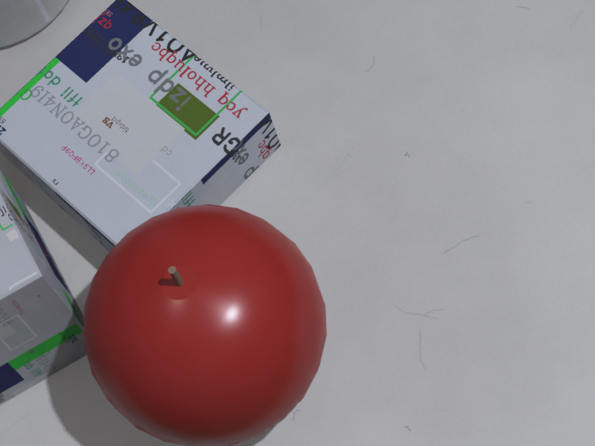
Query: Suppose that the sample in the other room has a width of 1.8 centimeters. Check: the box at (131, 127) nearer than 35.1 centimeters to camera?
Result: no
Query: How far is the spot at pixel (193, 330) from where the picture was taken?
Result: It's 44.9 centimeters away.
